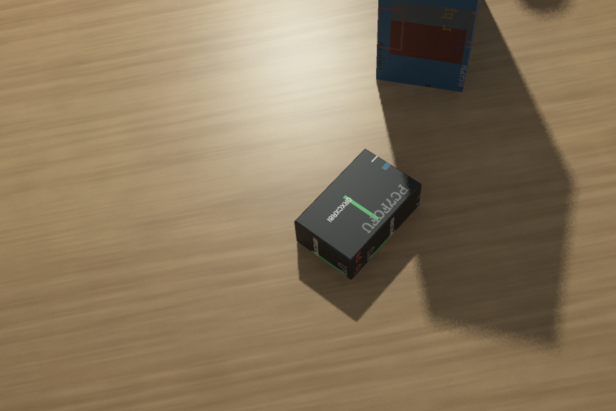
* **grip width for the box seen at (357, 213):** 51 millimetres
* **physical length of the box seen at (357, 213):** 76 millimetres
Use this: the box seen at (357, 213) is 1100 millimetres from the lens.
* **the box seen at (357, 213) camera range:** 1100 millimetres
